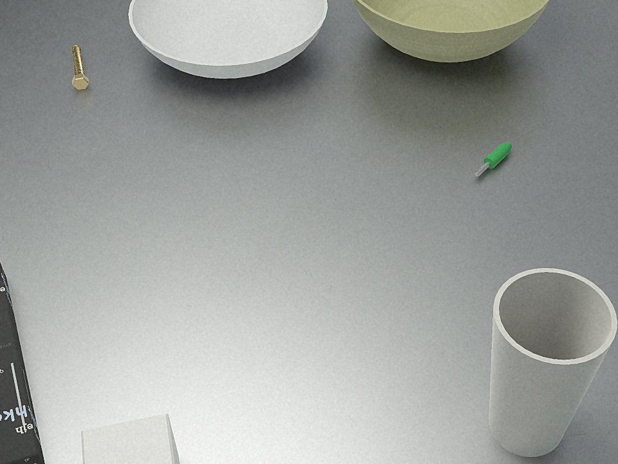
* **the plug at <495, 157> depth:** 74 centimetres
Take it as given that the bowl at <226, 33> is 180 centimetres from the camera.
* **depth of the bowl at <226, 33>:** 180 centimetres
